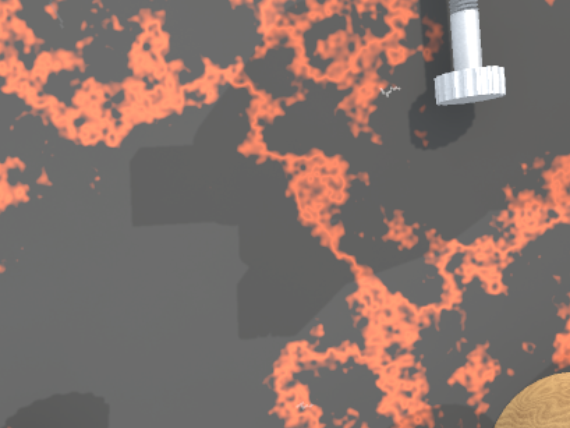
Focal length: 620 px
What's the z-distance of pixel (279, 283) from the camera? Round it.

About 19 centimeters from the camera.

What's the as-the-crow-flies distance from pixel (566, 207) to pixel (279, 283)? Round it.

Close to 10 centimeters.

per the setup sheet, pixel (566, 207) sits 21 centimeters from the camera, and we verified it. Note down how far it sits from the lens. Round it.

Depth: 21 centimeters.

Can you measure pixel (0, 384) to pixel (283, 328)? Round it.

9 centimeters

